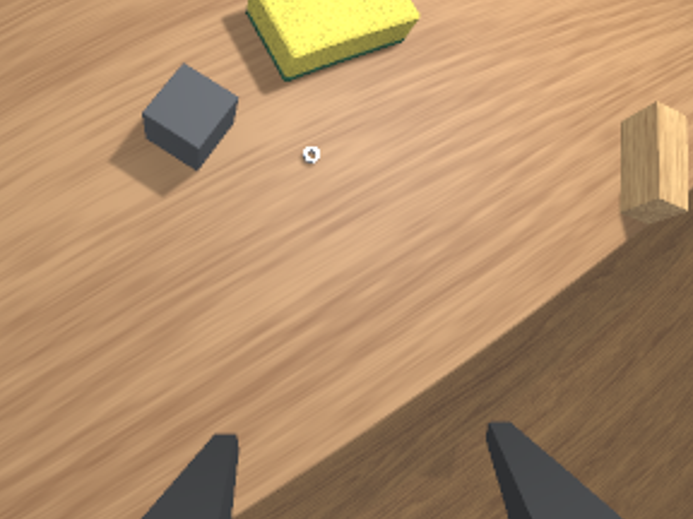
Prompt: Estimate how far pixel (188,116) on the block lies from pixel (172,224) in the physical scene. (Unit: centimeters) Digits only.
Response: 6.8

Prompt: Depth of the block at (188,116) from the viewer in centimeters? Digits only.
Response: 32.6

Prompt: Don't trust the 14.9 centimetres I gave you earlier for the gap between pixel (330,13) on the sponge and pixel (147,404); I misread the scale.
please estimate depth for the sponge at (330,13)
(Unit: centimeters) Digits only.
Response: 36.5

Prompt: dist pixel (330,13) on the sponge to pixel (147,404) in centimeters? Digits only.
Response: 26.8

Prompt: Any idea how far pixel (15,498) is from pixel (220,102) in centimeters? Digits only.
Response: 26.4

